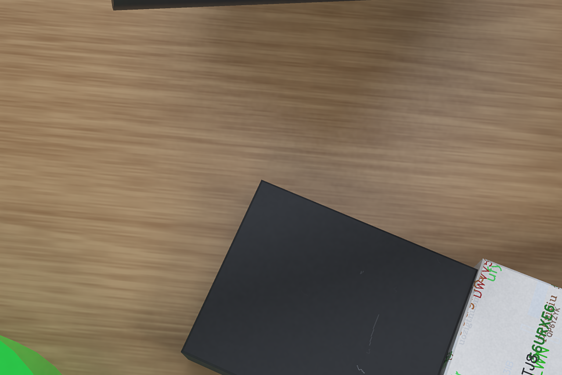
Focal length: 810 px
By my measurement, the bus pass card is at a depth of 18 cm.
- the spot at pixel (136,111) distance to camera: 33 cm
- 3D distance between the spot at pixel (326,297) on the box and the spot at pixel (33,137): 14 cm
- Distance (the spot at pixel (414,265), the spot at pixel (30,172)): 15 cm
